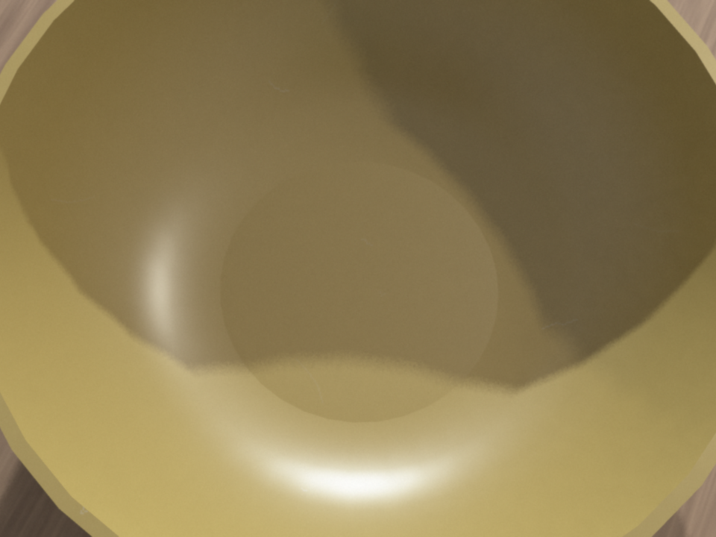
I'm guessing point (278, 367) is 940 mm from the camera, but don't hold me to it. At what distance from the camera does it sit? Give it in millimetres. 257 mm
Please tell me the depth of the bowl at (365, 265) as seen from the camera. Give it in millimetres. 267 mm
